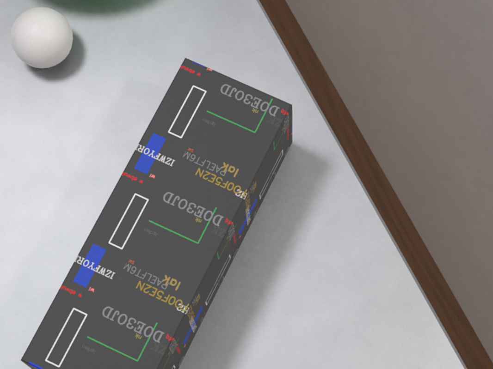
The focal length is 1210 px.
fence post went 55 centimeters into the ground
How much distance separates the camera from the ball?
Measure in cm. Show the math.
Actual size ≈ 3.9 cm
Edges: (10, 37), (72, 37)
Apparent size = 72 - 10 = 62 px
Depth = focal length · actual size / apparent size = 1210 · 3.9 / 62 = 76.1 cm
